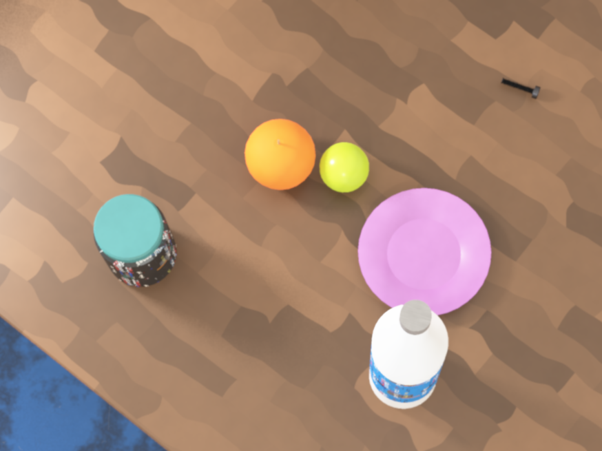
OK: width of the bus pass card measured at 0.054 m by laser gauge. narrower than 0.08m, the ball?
Yep.
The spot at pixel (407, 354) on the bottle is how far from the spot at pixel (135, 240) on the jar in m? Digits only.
0.34
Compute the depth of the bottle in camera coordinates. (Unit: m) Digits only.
1.39
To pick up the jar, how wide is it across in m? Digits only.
0.08
